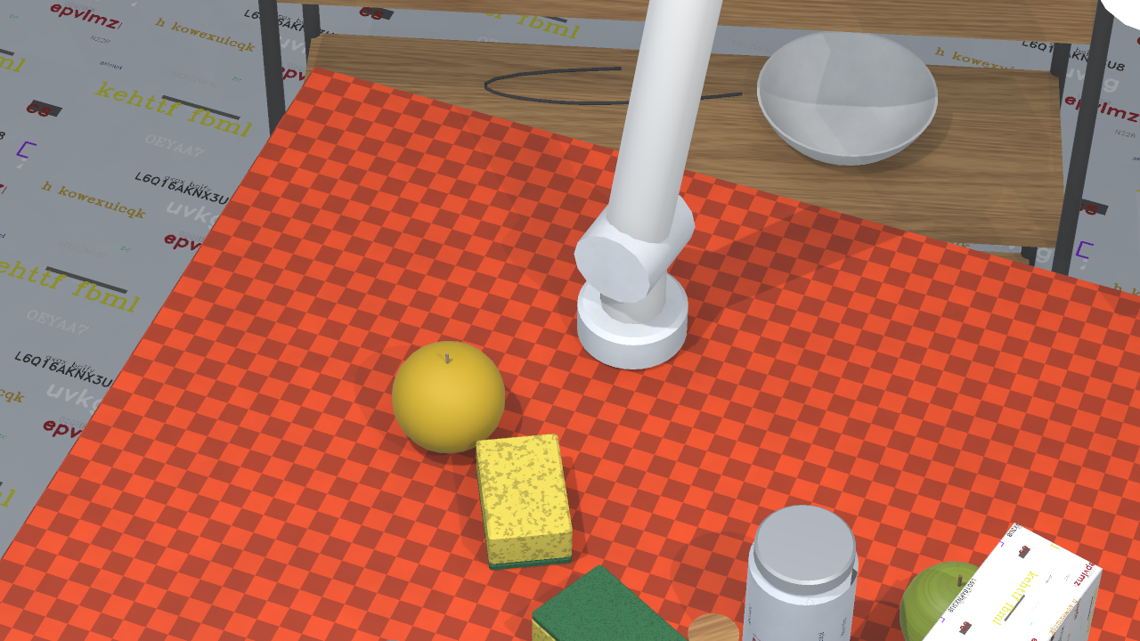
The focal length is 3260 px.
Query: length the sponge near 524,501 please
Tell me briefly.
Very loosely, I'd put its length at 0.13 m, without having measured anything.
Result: Looks like 0.1 m.
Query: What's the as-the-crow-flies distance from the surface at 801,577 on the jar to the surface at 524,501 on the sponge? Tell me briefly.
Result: Around 0.25 m, point to point.
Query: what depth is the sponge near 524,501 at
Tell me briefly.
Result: The depth is 2.29 m.
